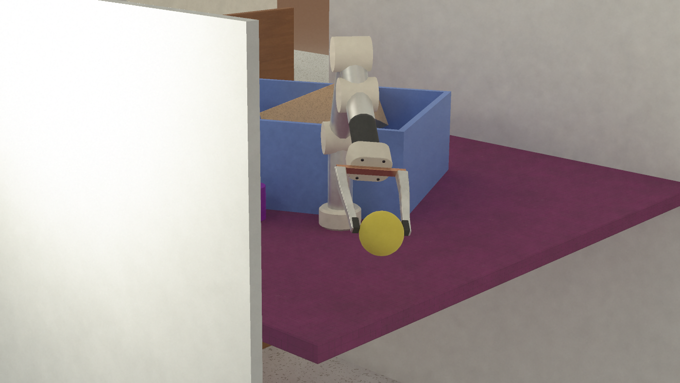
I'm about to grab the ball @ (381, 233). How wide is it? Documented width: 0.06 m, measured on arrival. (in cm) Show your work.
Actual size = 6.0 cm (as stated)
There's nothing to calculate: the width is 6.0 cm.
